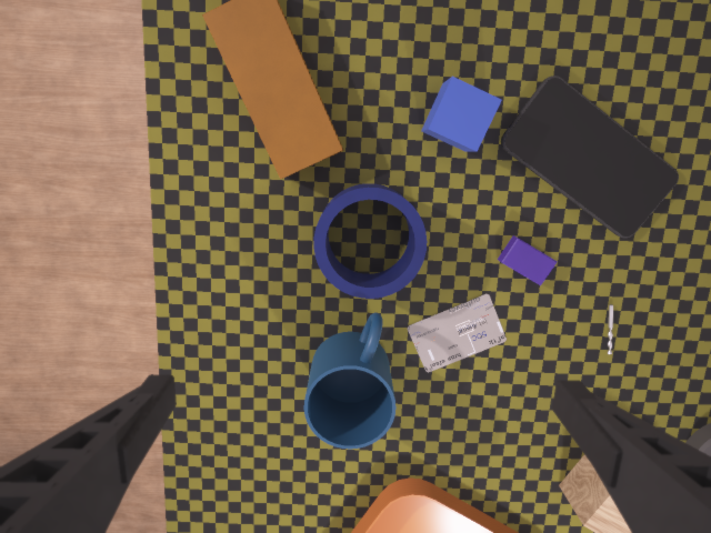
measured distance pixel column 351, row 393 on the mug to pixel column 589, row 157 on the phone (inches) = 12.4
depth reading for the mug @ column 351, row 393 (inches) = 19.6
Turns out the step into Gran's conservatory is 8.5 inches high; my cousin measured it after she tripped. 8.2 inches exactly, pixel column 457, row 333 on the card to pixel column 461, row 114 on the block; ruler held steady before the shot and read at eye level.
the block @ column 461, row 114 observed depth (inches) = 15.6
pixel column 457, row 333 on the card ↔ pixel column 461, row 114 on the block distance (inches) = 8.2
